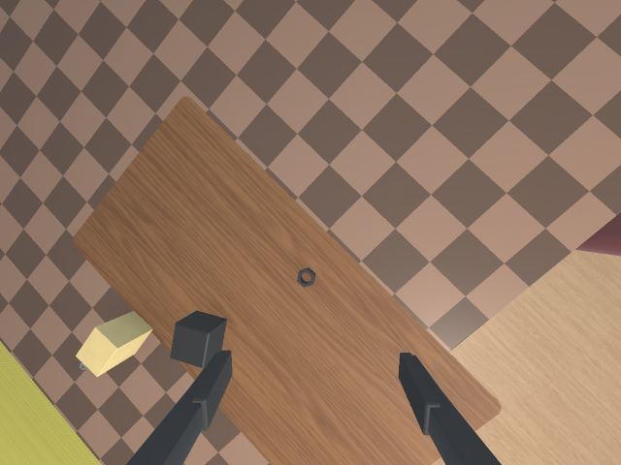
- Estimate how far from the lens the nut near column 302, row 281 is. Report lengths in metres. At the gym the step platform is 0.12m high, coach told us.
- ~0.301m
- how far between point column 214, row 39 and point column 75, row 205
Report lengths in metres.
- ~0.294m
